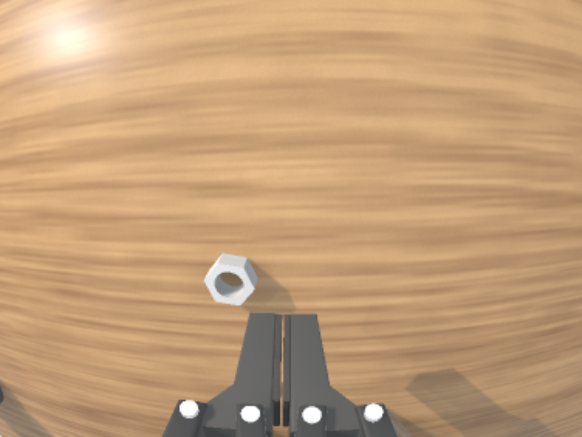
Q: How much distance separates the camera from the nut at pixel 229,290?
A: About 152 mm.
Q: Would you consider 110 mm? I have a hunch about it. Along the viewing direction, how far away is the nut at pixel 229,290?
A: About 152 mm.
